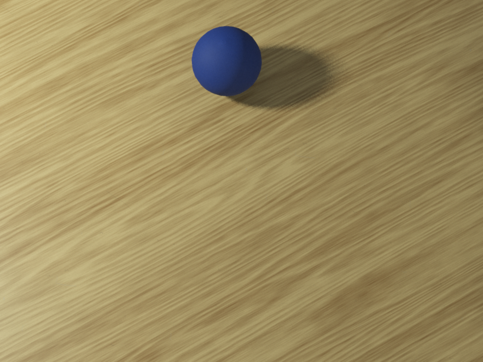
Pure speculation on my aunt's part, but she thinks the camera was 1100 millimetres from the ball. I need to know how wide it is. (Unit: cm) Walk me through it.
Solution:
Depth ≈ 94.7 cm
Edge pixels: (192, 61), (261, 61)
Size in pixels = 261 − 192 = 69 px
Focal length ≈ 1570 px
Real size = depth × size in pixels ÷ focal length = 94.7 × 69 ÷ 1570 = 4.2 cm
